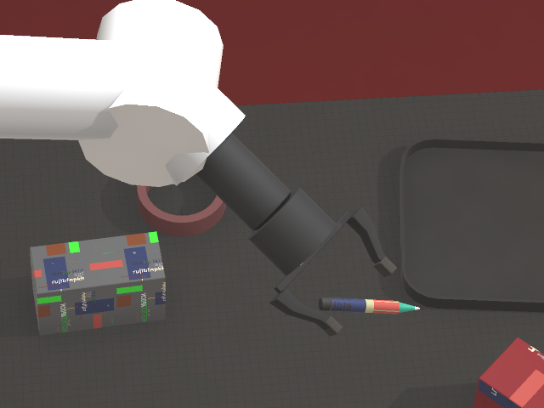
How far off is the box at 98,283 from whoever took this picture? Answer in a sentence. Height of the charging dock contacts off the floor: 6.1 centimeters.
The depth of the box at 98,283 is 245 centimeters.
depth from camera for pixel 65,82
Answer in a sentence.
The range from the camera to pixel 65,82 is 199 centimeters.
